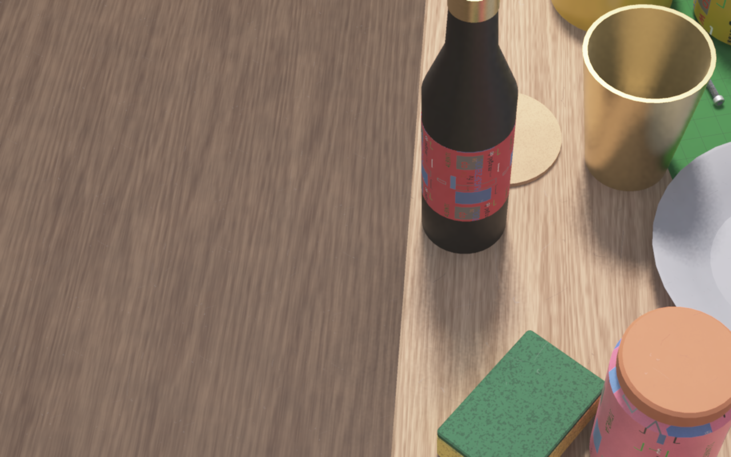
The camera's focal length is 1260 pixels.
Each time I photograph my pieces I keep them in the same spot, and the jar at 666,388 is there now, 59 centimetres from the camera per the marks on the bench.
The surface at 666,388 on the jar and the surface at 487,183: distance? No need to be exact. approximately 17 centimetres
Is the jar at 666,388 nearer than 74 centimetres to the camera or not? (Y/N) Y
